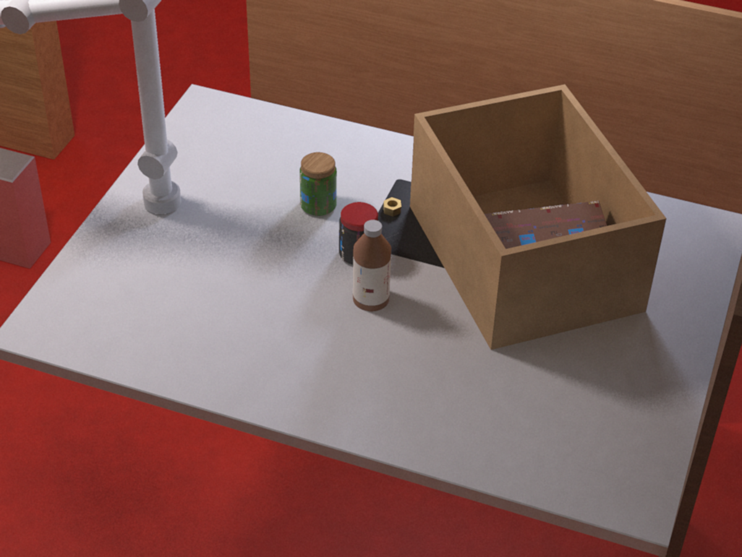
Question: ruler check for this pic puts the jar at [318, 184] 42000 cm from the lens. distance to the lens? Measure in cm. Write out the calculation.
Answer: 42000 cm can't be right, so I'll go by the picture.
Real size ≈ 6.8 cm
Opposite edges: (300, 184), (336, 184)
Size in pixels = 336 - 300 = 36 px
Focal length ≈ 1390 px
Depth = focal length * real size / size in pixels = 1390 * 6.8 / 36 = 262.6 cm
